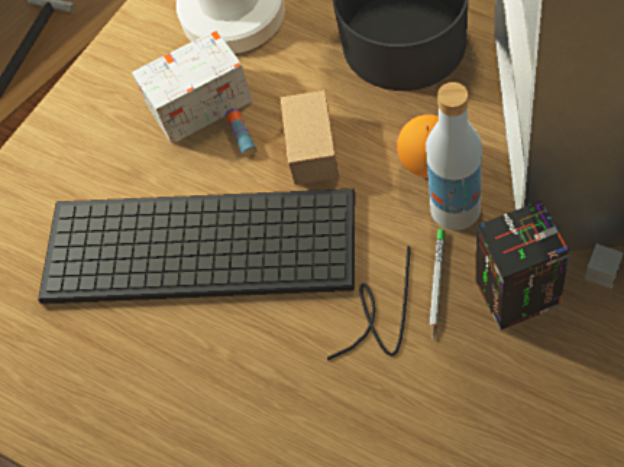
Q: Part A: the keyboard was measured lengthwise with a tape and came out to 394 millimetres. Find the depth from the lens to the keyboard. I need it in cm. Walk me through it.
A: True span = 39.4 cm, as given
Opposite edges: (46, 252), (354, 239)
Apparent span = sqrt((354 - 46)^2 + (252 - 239)^2) = 308 px
Focal length ≈ 1040 px
Distance from the camera = focal length * true span / apparent span = 1040 * 39.4 / 308 = 133.0 cm
